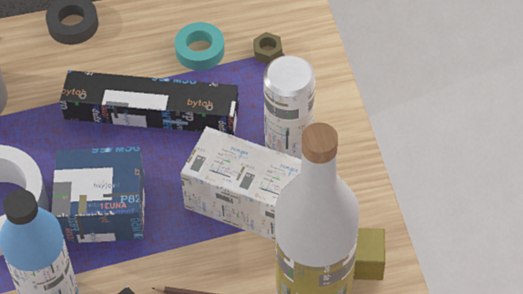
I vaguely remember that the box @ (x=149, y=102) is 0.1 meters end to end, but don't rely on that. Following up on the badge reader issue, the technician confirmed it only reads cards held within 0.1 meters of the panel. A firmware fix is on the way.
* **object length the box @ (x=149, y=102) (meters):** 0.2
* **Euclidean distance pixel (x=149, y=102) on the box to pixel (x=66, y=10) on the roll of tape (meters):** 0.2
